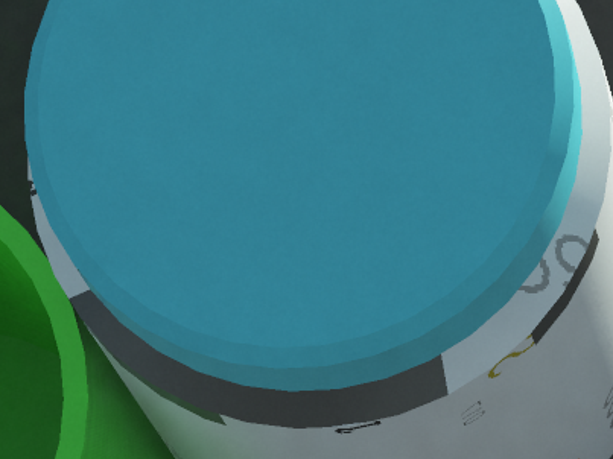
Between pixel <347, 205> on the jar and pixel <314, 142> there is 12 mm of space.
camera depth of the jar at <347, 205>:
952 mm
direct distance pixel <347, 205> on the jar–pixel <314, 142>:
12 mm
